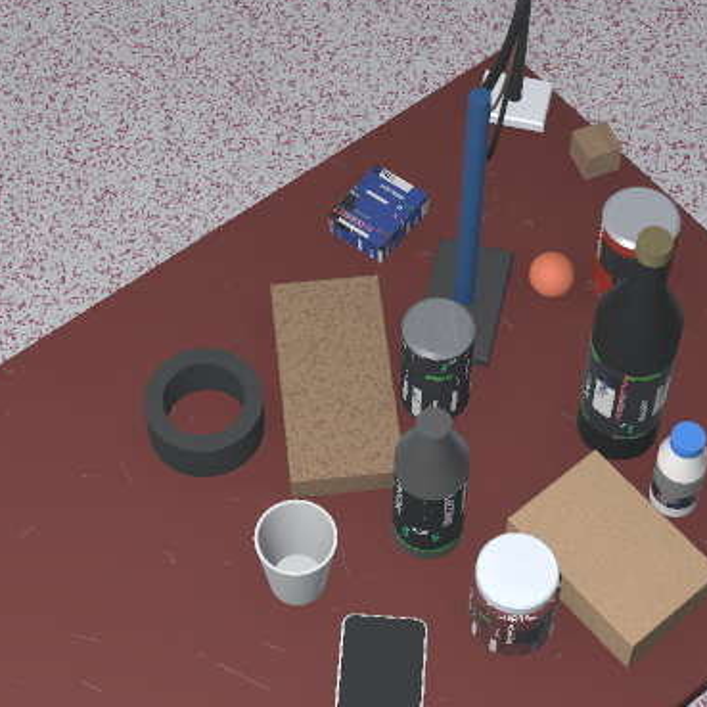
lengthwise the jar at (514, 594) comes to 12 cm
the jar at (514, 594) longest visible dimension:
12 cm
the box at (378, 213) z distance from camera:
225 cm
